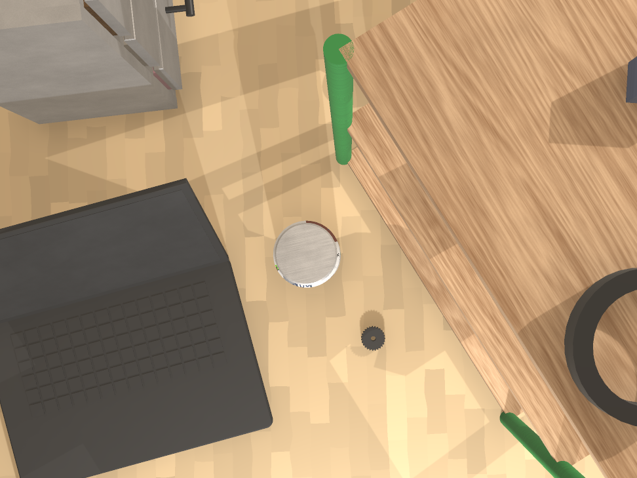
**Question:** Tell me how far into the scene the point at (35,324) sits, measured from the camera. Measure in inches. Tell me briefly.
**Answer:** Roughly 49.3 inches.

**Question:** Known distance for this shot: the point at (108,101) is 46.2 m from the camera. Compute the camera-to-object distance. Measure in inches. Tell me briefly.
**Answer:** 46.2 m can't be right. It looks like about 46.2 inches.

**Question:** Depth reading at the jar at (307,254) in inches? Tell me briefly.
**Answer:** Roughly 44 inches from the viewpoint.

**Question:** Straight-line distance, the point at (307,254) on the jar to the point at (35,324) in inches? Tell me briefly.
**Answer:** approx 15.4 inches

